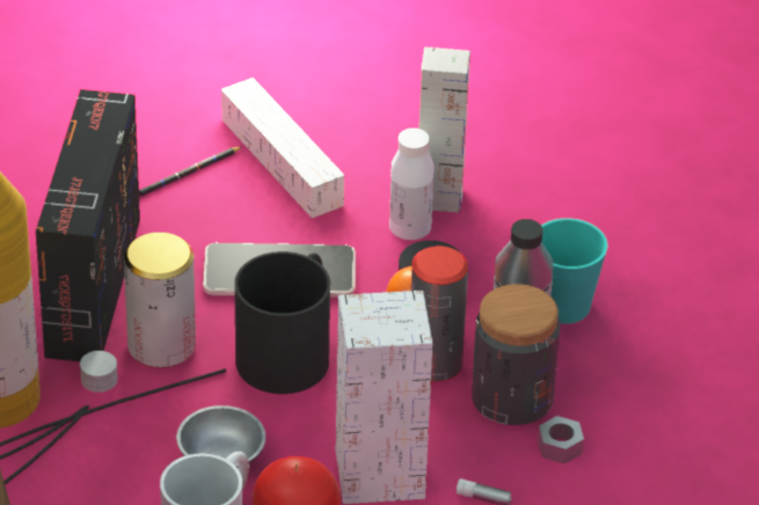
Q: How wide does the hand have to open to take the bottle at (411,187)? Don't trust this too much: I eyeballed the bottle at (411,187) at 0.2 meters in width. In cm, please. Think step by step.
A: Depth ≈ 302.3 cm
Edge pixels: (390, 183), (432, 184)
Size in pixels = sqrt((432 - 390)^2 + (184 - 183)^2) = 42 px
Focal length ≈ 3030 px
True size = depth * size in pixels / focal length = 302.3 * 42 / 3030 = 4.2 cm
